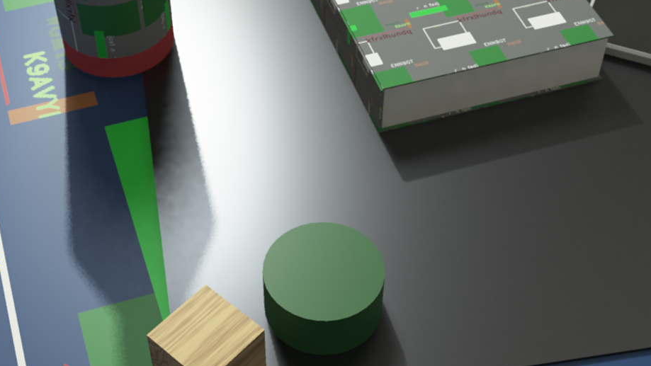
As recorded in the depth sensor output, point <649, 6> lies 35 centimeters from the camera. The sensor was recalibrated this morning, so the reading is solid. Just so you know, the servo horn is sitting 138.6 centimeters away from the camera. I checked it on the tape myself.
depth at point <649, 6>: 35 centimeters
